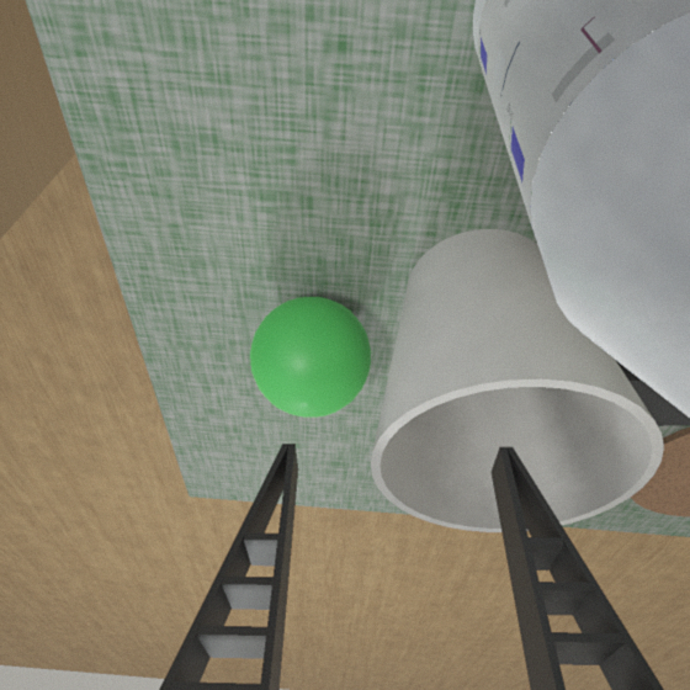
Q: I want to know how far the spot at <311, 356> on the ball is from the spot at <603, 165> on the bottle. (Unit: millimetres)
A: 145 mm
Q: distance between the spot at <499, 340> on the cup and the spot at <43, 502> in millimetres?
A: 2275 mm
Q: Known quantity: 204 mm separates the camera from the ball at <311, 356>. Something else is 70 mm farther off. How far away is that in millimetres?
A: 274 mm
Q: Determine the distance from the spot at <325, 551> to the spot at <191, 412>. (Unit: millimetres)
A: 2023 mm
